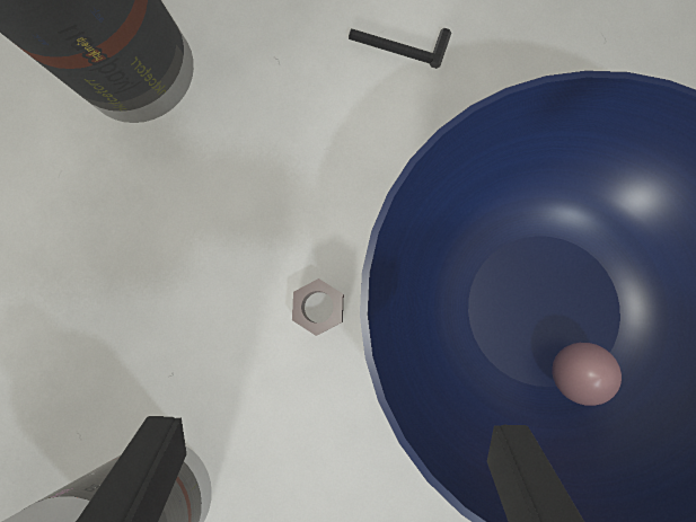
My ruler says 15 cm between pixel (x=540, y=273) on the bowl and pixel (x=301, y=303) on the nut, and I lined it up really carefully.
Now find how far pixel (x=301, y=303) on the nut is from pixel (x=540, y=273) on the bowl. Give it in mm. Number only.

150

